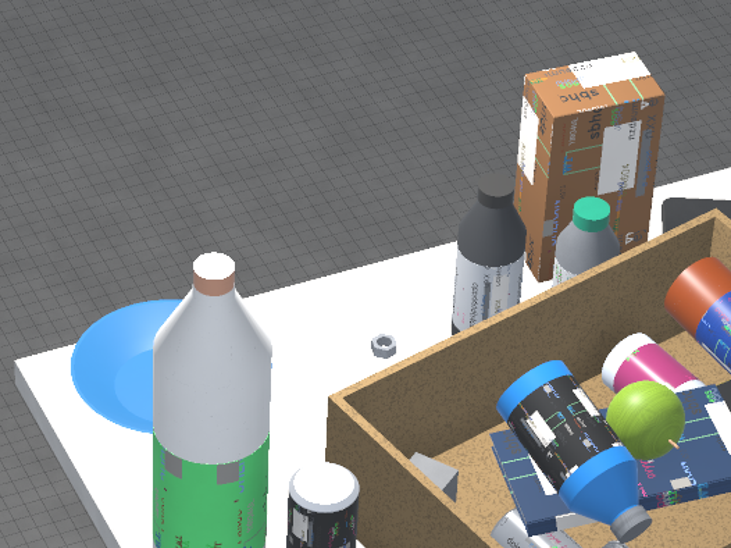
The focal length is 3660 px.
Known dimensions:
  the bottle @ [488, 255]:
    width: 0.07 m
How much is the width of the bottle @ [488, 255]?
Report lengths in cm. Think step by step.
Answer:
Actual size = 7.0 cm (as stated)
So the width is 7.0 cm.
